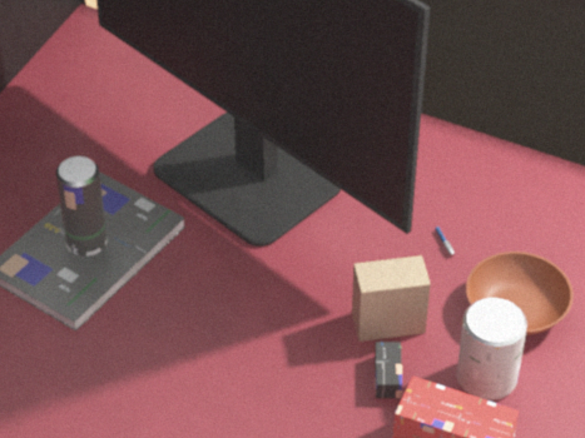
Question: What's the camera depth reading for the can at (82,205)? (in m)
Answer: 2.02

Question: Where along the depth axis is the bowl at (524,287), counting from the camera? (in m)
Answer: 2.07

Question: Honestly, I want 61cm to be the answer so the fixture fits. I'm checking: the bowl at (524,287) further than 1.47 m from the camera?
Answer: yes

